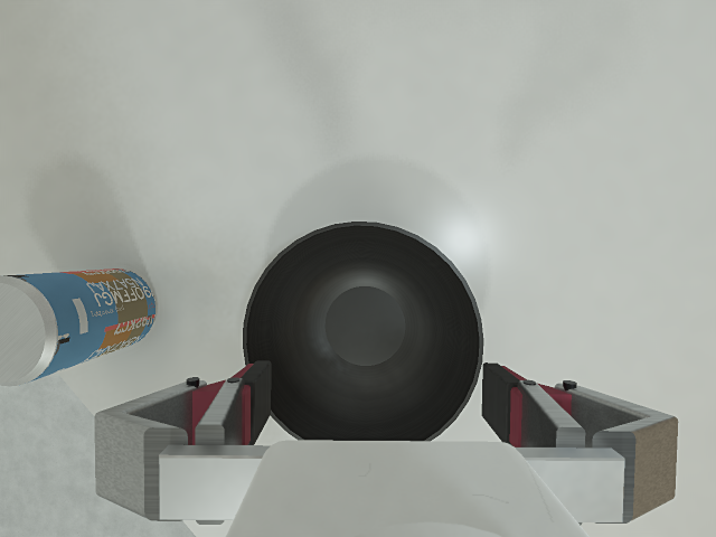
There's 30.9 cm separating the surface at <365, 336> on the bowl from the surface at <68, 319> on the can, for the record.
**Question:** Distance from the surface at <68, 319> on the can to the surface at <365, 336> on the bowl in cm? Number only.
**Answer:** 30.9

